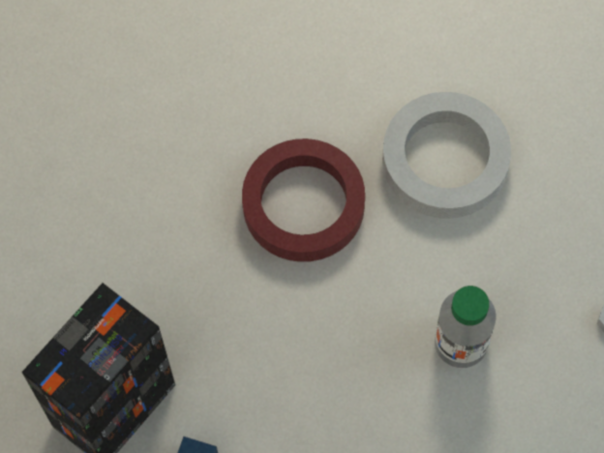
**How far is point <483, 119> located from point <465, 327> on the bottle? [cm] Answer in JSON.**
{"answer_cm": 23}

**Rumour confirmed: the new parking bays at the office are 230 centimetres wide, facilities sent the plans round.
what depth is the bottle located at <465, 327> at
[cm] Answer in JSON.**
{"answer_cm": 135}

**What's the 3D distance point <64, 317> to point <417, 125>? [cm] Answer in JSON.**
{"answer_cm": 36}

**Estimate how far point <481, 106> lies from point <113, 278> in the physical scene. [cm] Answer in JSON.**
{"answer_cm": 36}

